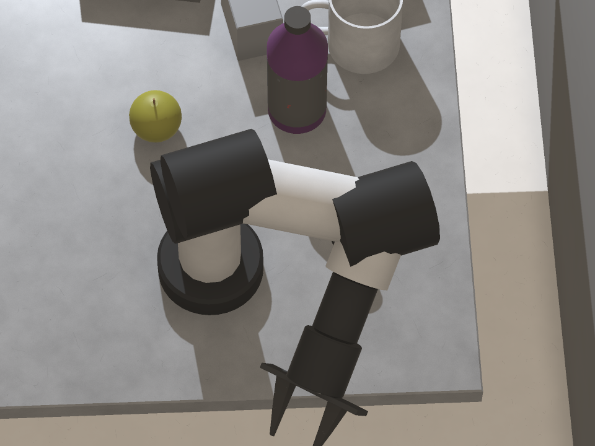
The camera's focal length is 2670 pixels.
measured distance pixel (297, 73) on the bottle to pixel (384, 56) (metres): 0.17
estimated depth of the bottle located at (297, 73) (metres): 3.03
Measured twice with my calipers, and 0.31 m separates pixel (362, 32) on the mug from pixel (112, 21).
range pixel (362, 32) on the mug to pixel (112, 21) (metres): 0.31
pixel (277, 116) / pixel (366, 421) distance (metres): 0.77
